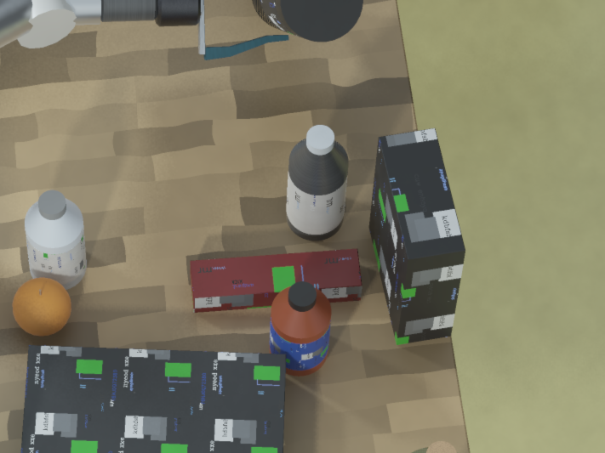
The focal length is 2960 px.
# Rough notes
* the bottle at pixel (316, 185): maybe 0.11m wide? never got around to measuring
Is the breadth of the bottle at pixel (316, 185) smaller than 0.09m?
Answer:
Yes.
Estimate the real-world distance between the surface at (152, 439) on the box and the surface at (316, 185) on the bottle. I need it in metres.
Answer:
0.33
